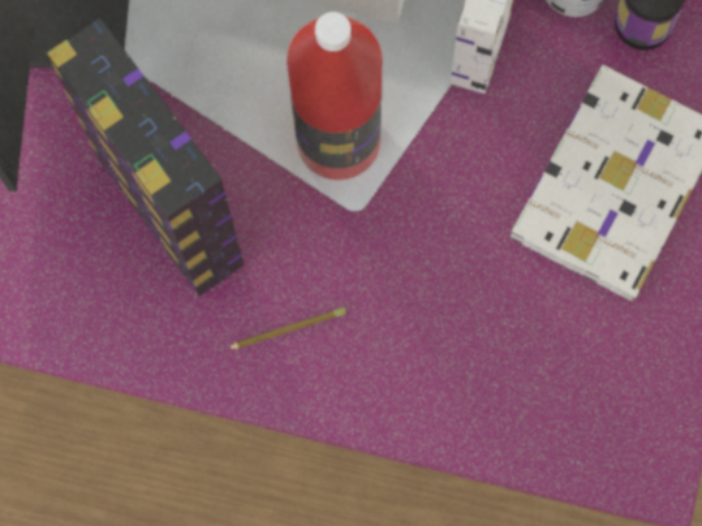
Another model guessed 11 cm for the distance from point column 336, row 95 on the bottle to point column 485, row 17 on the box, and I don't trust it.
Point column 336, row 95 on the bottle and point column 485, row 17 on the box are 19 cm apart.
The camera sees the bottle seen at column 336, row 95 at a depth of 163 cm.
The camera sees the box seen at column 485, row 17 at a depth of 173 cm.
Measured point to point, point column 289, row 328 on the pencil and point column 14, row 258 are 29 cm apart.
